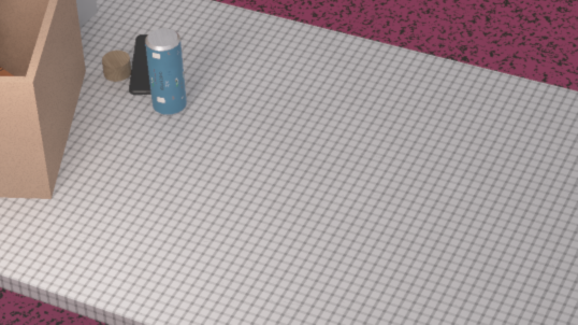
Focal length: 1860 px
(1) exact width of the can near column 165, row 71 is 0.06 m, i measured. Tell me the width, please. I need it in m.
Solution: 0.06m
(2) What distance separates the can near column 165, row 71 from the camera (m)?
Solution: 3.35m
